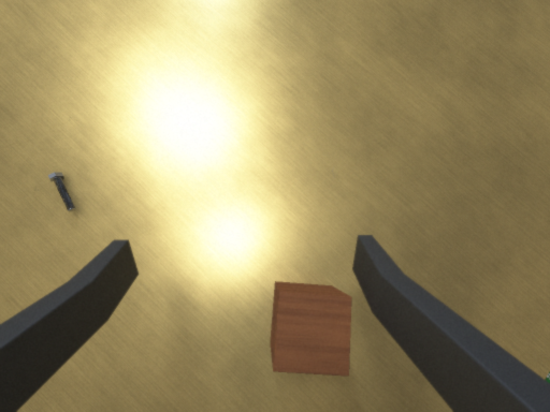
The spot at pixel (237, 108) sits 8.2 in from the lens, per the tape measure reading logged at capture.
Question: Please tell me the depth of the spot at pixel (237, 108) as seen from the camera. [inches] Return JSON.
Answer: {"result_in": 8.2}

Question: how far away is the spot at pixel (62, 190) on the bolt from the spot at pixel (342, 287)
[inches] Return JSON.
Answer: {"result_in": 8.5}

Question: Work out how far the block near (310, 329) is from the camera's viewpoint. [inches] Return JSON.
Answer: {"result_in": 5.7}

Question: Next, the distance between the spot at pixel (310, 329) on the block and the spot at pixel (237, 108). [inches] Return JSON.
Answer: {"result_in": 6.7}

